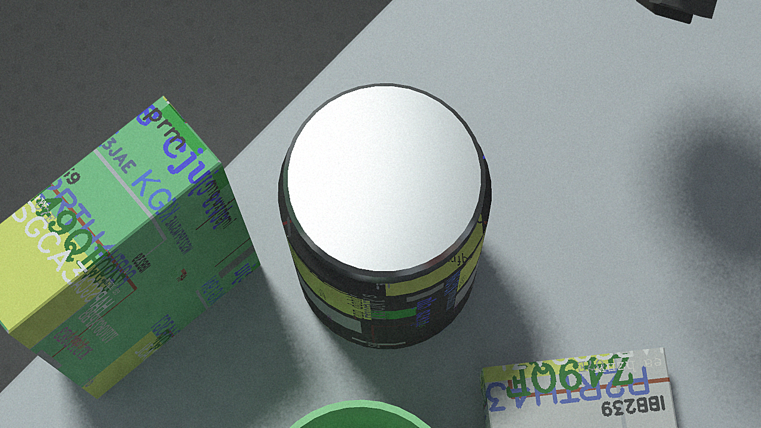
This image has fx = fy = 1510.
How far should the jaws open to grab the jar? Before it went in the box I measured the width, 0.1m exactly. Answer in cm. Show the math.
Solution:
Physical size: about 10.0 cm (from the question)
There's nothing to calculate: the width is 10.0 cm.
